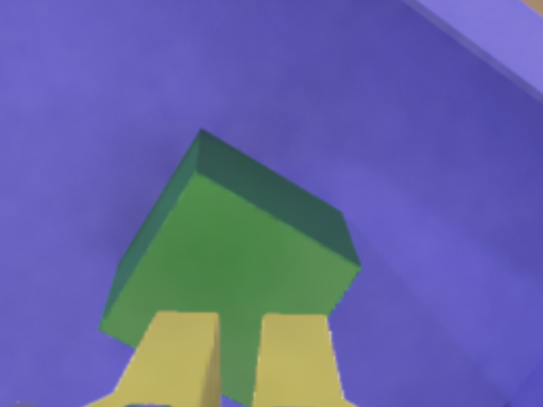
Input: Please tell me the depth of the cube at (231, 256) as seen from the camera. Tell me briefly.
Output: Around 16.6 centimetres.
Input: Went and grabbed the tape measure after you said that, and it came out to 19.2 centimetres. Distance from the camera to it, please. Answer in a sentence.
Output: It's 19.2 centimetres away.
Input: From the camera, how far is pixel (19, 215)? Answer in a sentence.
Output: The depth is 22.8 centimetres.
